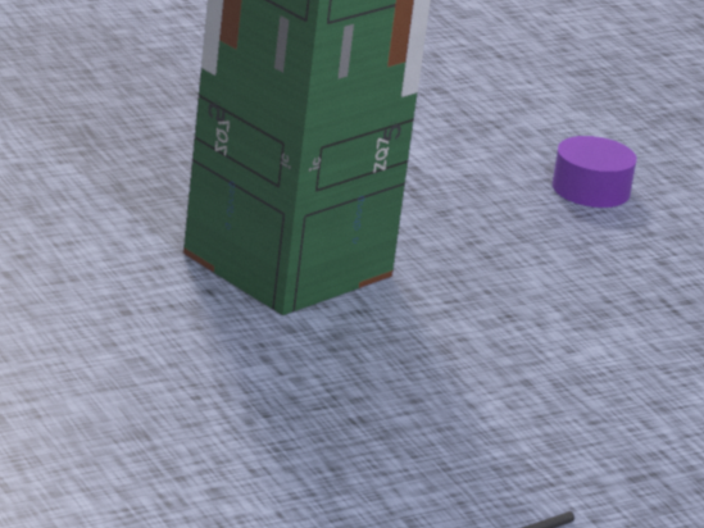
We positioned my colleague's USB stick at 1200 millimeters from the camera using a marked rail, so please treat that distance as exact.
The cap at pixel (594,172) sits 1307 millimeters from the camera.
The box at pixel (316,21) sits 1127 millimeters from the camera.
